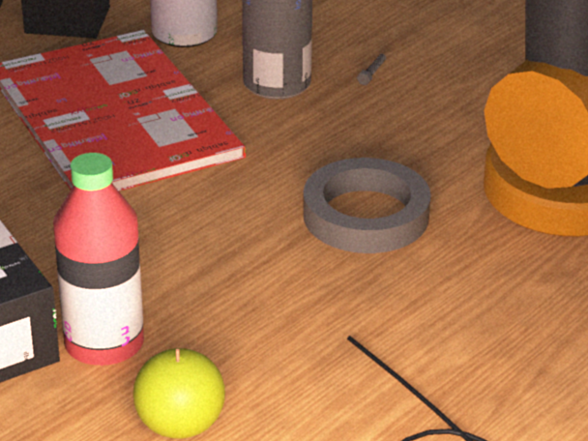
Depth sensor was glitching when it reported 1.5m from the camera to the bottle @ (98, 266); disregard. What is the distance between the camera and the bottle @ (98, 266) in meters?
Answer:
1.3
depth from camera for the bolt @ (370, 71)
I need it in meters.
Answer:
1.7
